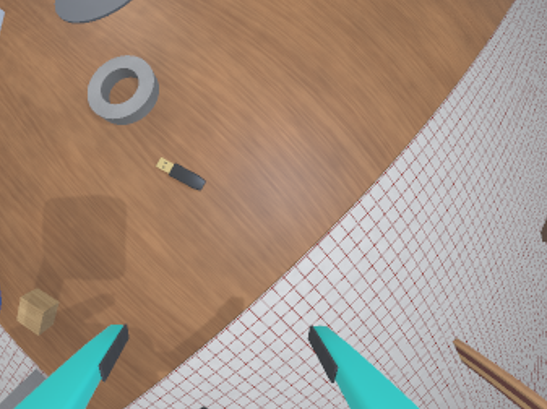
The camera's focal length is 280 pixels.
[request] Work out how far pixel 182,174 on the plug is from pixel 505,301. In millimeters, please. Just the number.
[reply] 1850
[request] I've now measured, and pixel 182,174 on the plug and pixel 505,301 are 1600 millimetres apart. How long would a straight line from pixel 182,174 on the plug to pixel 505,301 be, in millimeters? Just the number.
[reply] 1600
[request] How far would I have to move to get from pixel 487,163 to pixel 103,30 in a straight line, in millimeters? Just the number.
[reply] 1340
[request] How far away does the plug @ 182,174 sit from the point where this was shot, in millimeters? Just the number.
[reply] 170
